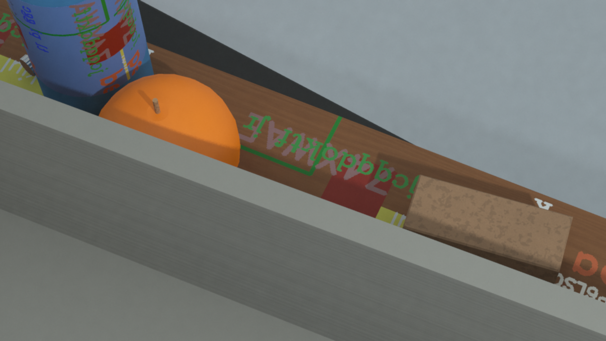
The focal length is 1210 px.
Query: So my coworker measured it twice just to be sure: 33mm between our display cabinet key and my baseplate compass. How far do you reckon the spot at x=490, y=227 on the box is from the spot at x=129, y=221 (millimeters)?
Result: 169mm.
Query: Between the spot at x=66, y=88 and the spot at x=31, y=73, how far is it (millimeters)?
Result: 64mm.
